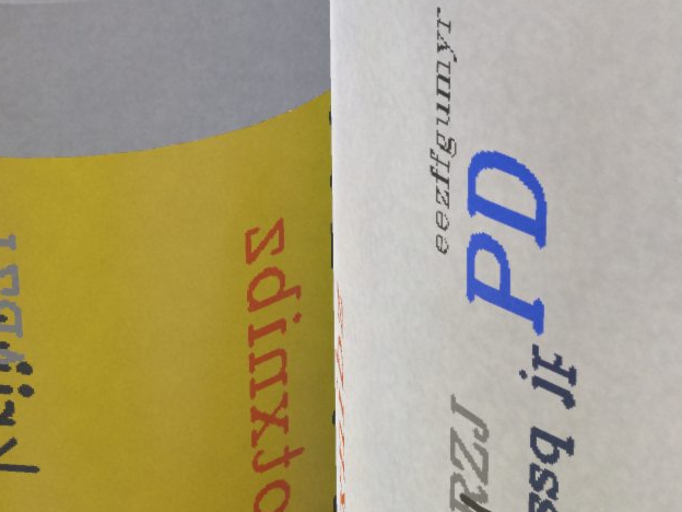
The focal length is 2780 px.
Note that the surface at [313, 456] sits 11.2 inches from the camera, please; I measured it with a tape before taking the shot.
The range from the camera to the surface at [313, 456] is 11.2 inches.
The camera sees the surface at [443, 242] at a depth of 7.6 inches.
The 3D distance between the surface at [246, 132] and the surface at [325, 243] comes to 0.7 inches.
